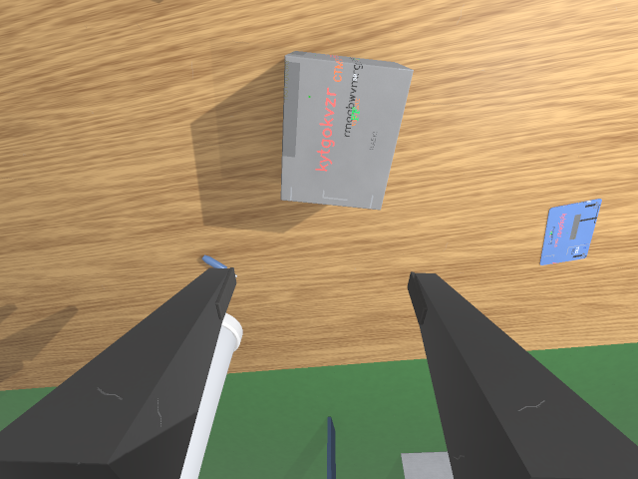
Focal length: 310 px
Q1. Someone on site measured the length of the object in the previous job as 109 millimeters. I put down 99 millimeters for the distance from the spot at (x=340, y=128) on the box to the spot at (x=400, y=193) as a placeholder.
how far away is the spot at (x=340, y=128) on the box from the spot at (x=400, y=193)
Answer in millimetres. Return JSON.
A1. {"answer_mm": 138}

